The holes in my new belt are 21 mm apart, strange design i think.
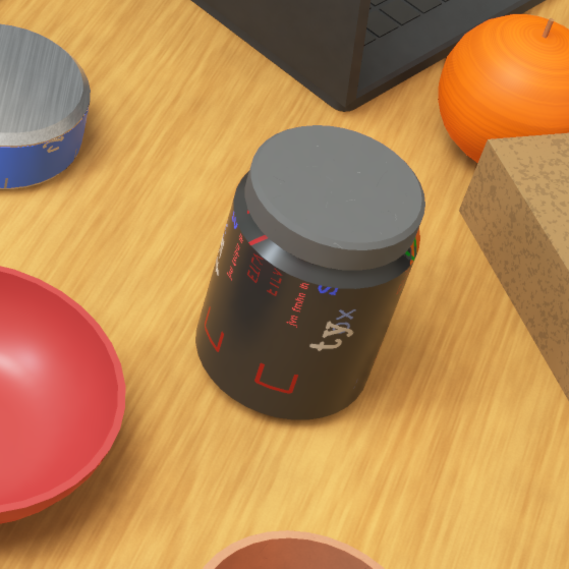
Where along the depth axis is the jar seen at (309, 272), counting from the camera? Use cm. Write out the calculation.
Real span ≈ 12.2 cm
Edges: (271, 416), (352, 130)
Apparent span = √((352 - 271)² + (416 - 130)²) = 297 px
Focal length ≈ 1750 px
Depth = focal length × real span / apparent span = 1750 × 12.2 / 297 = 71.9 cm
